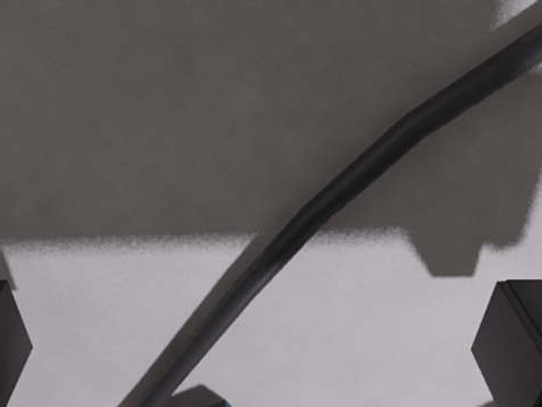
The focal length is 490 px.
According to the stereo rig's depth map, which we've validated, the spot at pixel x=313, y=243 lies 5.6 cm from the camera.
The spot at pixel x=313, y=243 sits 5.6 cm from the camera.
